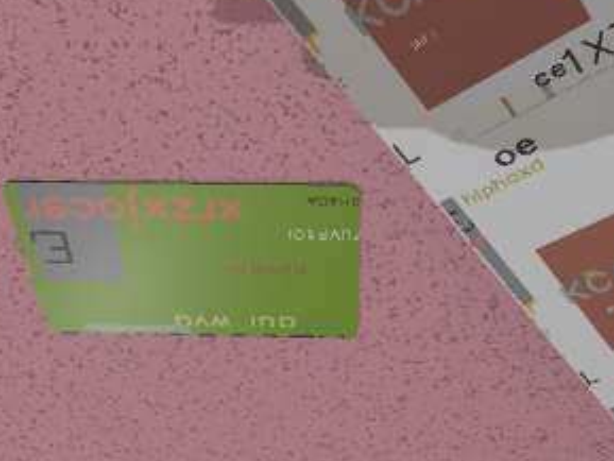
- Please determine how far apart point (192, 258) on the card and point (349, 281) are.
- 0.041 m
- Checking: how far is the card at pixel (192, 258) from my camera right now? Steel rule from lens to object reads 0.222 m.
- 0.222 m
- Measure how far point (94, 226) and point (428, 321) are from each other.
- 0.09 m
